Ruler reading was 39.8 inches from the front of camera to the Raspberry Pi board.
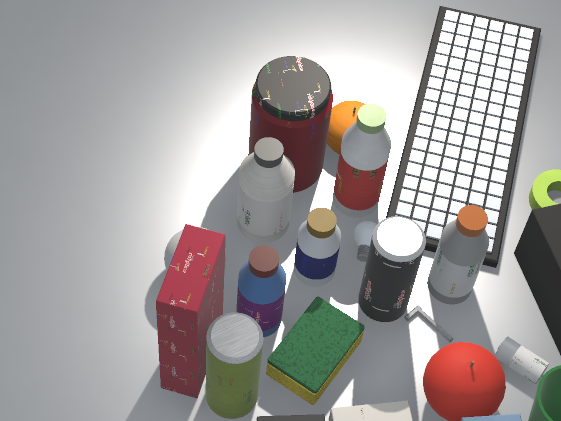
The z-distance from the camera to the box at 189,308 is 42.1 inches.
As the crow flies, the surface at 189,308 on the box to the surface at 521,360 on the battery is 14.8 inches.
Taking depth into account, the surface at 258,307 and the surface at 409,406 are 7.1 inches apart.
